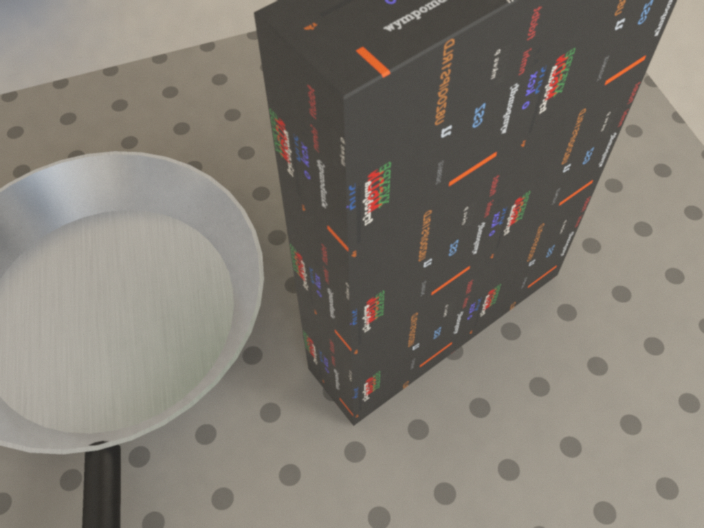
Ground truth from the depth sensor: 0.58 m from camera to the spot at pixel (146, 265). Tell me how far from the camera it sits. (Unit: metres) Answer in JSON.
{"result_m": 0.58}
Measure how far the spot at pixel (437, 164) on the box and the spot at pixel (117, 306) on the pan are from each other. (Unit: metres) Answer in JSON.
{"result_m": 0.329}
